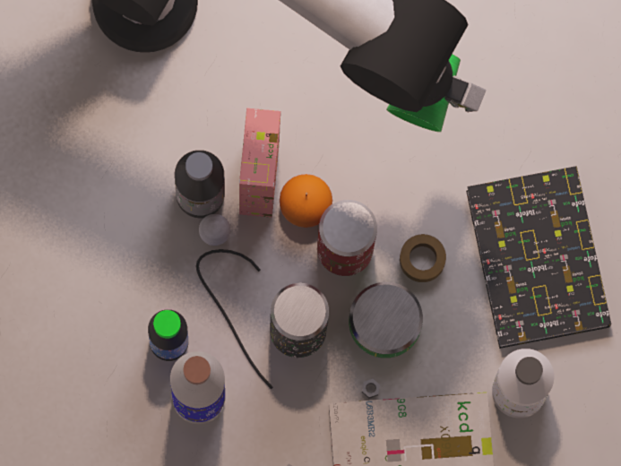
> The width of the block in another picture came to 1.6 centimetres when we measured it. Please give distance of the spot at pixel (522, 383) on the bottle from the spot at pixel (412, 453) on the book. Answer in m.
0.18 metres
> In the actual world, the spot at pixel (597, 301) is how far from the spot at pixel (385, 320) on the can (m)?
0.25 metres
